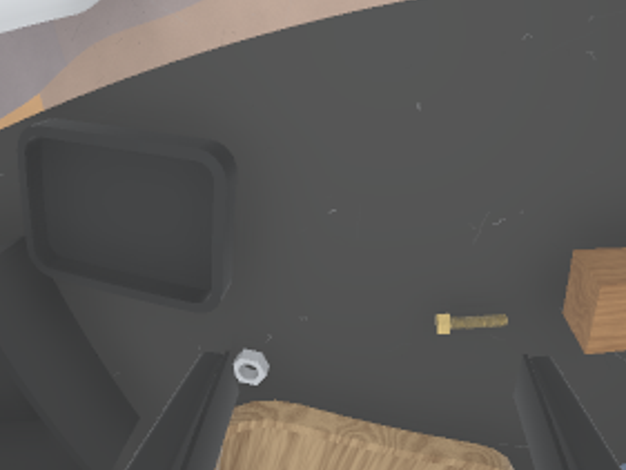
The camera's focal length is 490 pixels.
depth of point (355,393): 9.9 in
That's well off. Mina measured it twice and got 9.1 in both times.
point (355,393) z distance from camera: 9.1 in
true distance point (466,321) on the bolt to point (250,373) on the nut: 4.1 in
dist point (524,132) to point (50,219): 8.5 in
